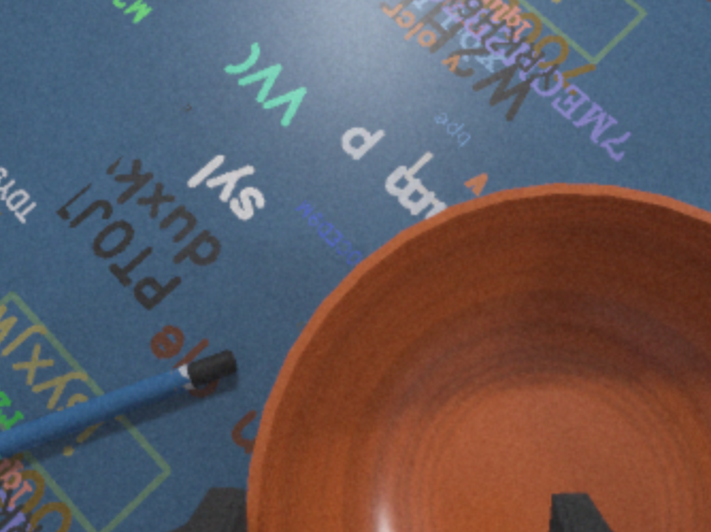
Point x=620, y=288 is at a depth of 0.234 meters.
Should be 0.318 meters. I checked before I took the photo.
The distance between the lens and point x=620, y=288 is 0.318 meters.
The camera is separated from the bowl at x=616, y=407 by 0.33 meters.
